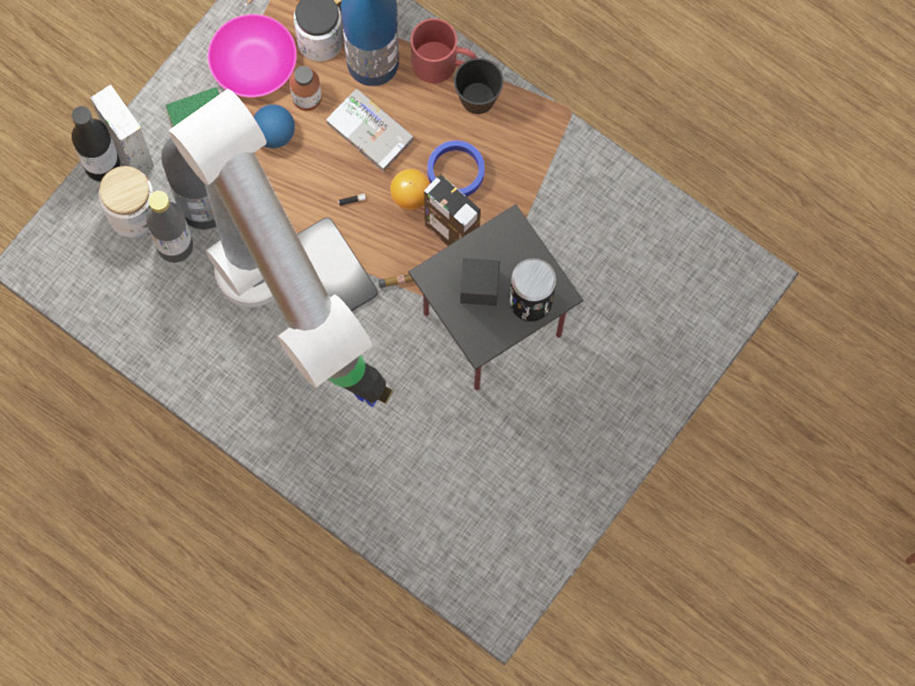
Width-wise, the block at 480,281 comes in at 0.06 m.
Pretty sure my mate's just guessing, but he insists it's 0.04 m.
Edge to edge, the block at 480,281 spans 0.06 m.
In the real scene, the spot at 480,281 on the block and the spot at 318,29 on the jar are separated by 0.56 m, point to point.
